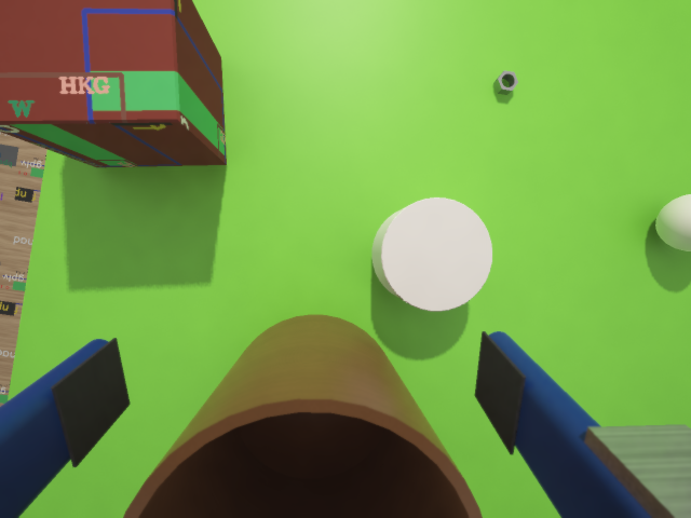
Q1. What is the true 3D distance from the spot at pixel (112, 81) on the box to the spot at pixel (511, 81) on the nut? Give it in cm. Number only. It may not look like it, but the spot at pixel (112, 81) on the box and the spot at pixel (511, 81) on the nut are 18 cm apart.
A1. 18

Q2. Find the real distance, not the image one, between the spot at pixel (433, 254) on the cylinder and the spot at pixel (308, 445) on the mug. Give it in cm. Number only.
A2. 11.5

